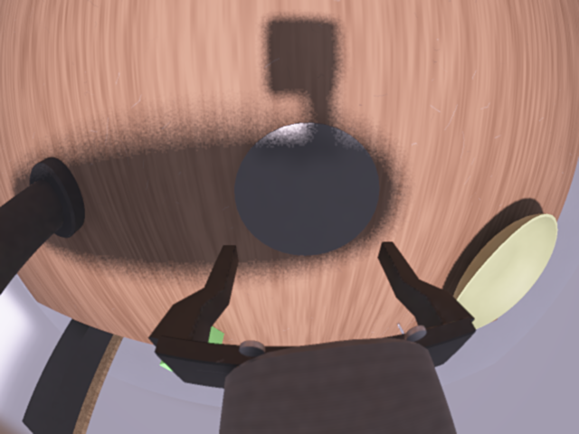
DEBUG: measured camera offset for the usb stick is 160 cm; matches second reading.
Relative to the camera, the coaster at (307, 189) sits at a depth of 15.6 cm.
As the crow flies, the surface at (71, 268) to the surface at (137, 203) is 21.3 cm.
